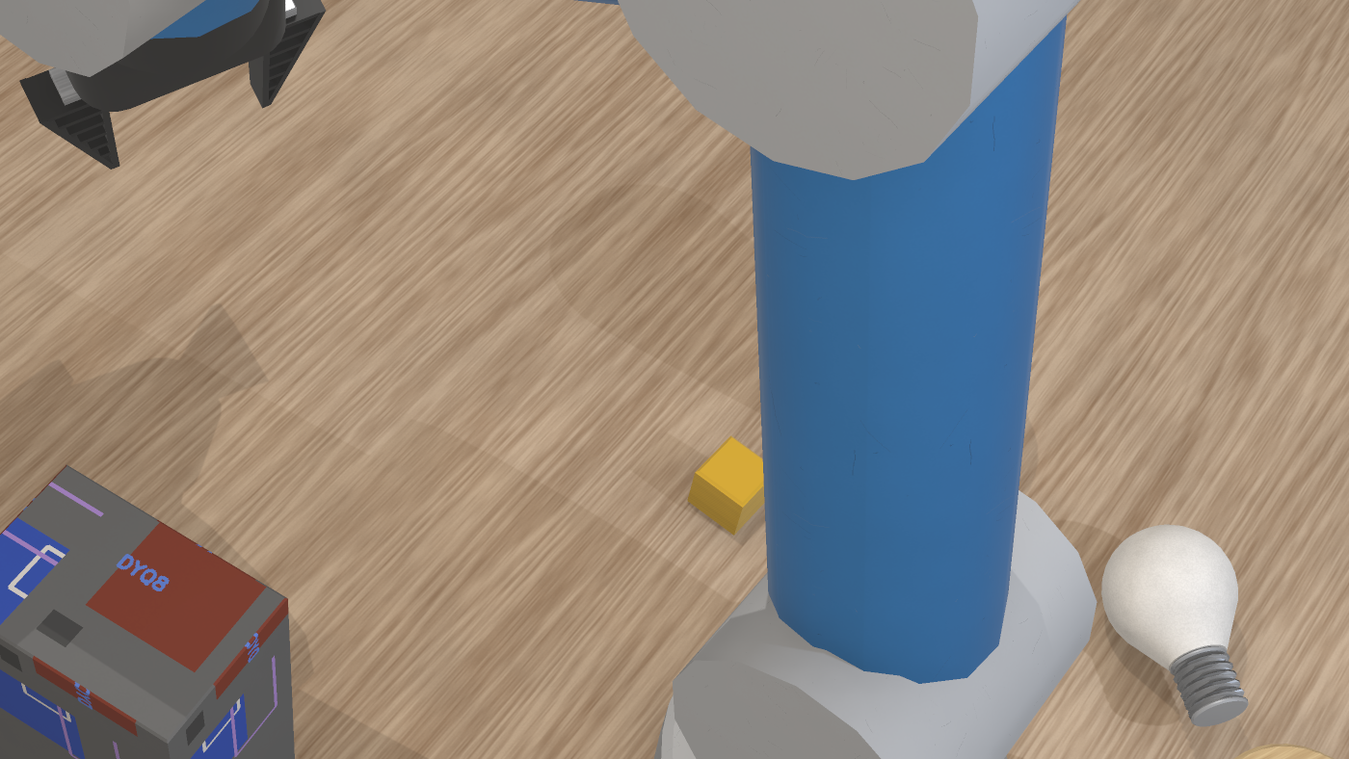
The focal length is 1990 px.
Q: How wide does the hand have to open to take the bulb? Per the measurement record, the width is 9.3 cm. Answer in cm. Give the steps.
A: True size: about 9.3 cm, as given
There's nothing to calculate: the width is 9.3 cm.
